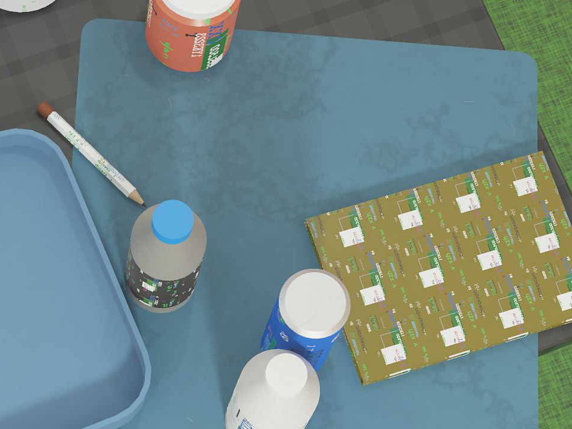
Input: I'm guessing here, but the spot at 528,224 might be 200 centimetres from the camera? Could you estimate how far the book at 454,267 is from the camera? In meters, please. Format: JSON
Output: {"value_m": 1.68}
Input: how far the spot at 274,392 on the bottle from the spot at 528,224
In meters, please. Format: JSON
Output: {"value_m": 0.32}
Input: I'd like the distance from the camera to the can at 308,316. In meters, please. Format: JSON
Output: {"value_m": 1.53}
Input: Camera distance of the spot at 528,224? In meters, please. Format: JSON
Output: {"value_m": 1.7}
